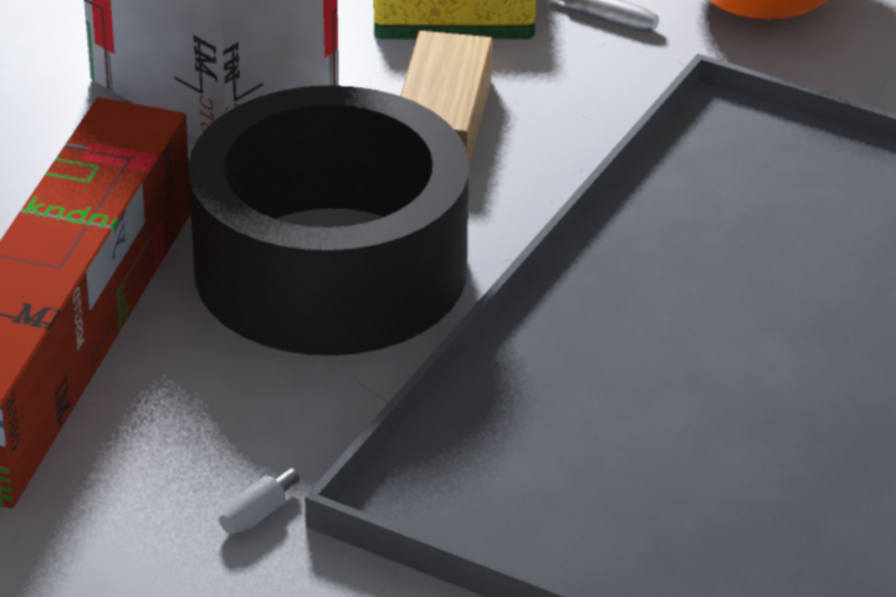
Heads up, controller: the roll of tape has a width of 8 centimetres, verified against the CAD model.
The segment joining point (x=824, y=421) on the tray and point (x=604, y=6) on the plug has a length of 21 centimetres.
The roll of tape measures 8 centimetres across.
